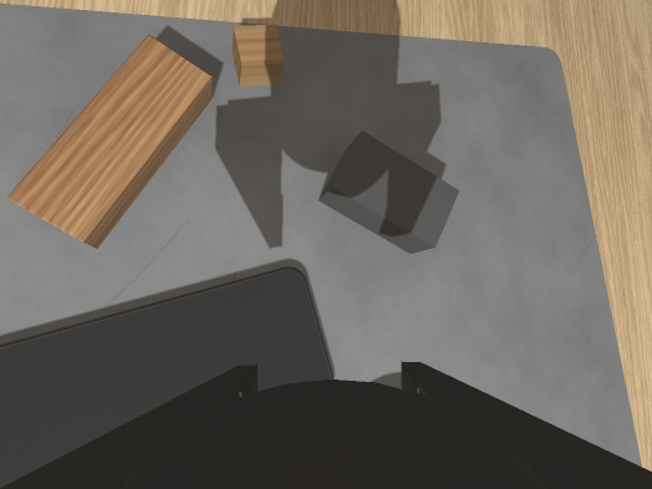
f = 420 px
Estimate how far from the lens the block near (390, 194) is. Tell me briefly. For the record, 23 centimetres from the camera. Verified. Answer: It's 23 centimetres away.
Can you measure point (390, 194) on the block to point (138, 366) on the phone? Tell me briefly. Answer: 15.6 centimetres
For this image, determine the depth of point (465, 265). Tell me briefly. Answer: 27.2 centimetres from the camera.
